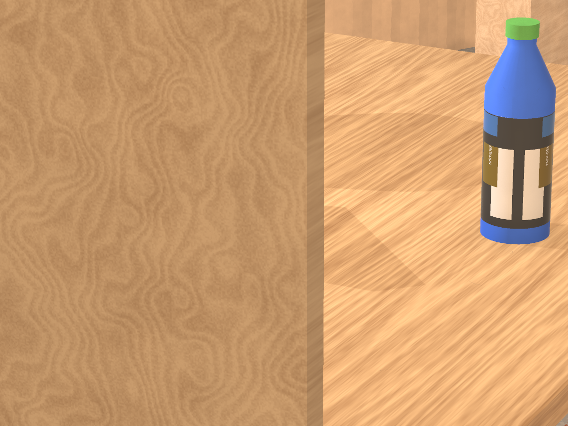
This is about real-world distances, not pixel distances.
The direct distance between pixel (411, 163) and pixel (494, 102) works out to 0.3 metres.
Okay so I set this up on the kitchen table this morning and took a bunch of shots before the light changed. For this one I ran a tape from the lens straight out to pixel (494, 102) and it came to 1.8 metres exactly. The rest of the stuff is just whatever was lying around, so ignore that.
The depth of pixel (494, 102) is 1.8 metres.
